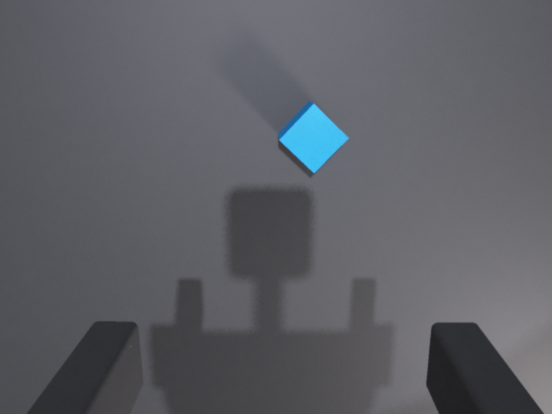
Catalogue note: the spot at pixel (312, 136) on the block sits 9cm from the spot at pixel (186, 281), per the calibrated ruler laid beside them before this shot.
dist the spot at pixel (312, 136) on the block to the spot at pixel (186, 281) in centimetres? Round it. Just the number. 9
